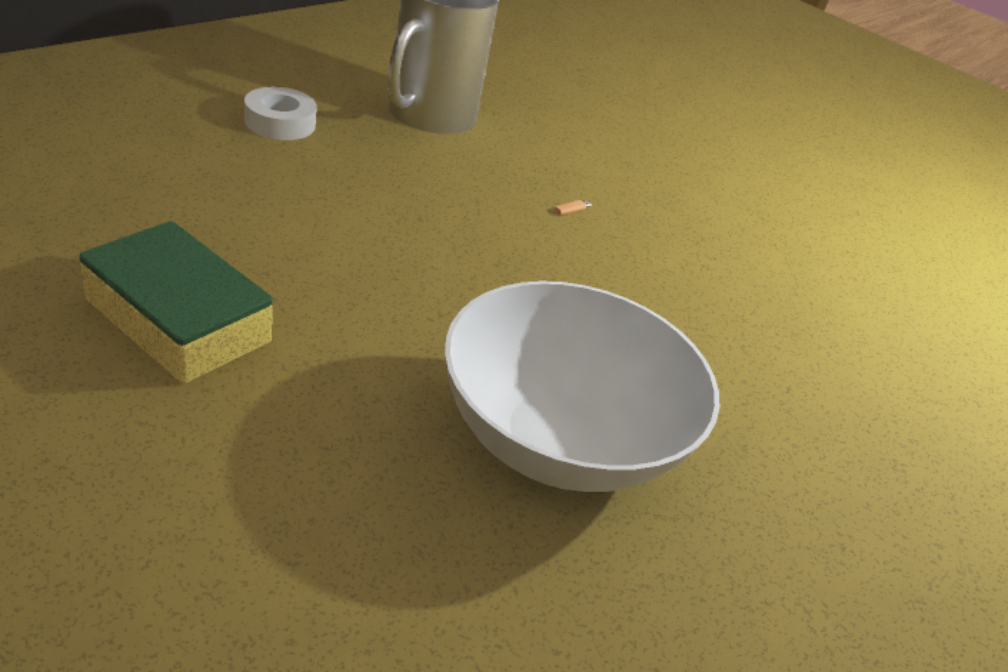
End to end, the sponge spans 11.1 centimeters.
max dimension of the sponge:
11.1 centimeters
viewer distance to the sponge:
53.2 centimeters
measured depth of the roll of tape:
76 centimeters
